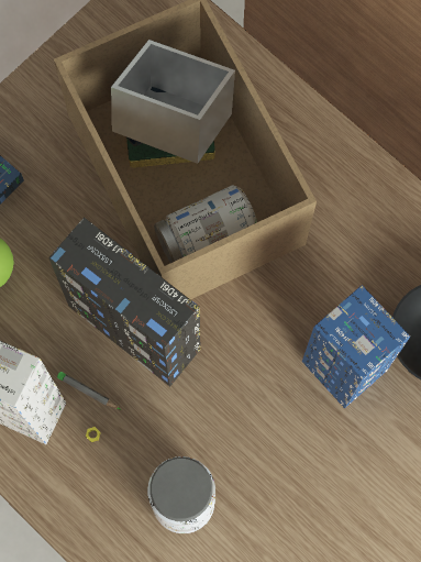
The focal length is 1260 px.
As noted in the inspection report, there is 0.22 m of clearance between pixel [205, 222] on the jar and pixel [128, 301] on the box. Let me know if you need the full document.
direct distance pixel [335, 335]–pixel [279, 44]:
1.01 m
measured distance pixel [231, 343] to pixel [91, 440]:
0.21 m
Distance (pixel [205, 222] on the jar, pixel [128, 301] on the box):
0.22 m
